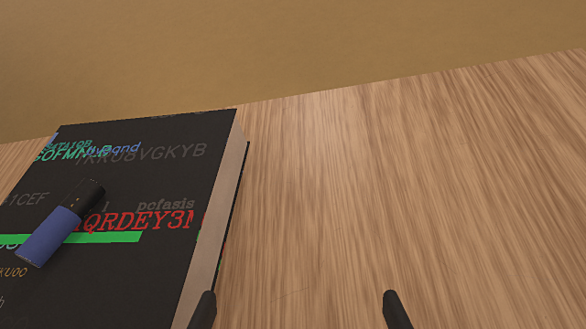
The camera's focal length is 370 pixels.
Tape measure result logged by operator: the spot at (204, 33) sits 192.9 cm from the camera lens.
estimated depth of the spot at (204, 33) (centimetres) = 192.9
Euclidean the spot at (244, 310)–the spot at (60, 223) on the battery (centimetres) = 10.6
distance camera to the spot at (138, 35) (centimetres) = 208.1
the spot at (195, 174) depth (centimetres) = 21.4
